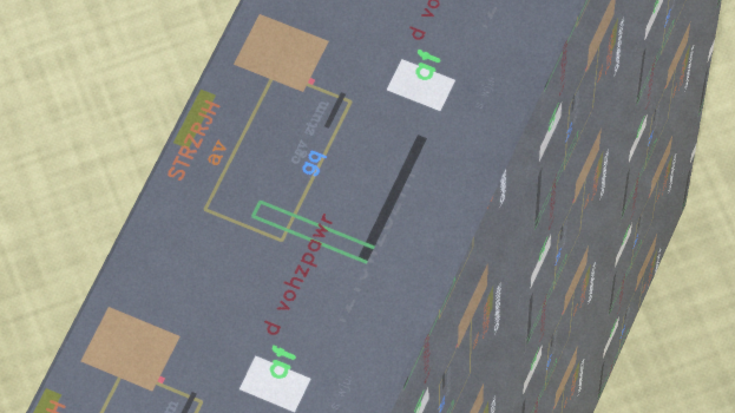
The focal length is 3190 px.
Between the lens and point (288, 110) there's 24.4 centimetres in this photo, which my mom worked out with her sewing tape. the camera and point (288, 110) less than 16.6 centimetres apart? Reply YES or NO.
NO.
